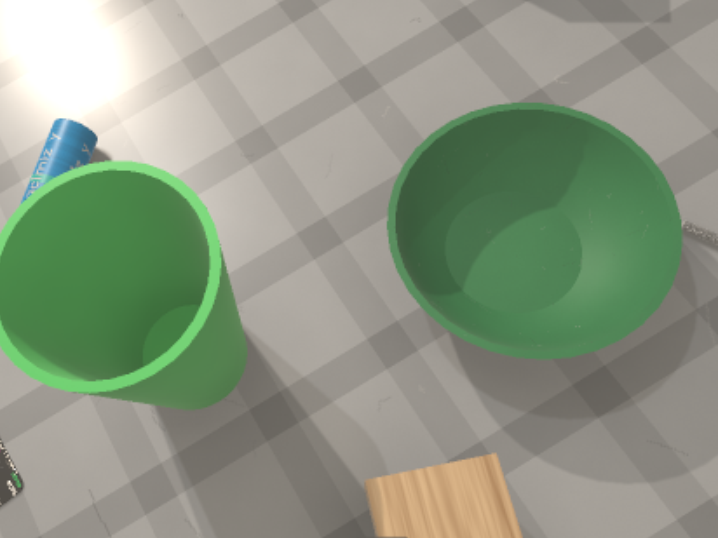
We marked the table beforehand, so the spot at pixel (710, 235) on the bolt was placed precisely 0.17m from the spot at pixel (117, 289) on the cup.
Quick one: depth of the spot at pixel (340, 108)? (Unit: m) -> It's 0.228m away.
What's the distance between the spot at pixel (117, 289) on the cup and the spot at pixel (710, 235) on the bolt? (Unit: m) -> It's 0.17m.
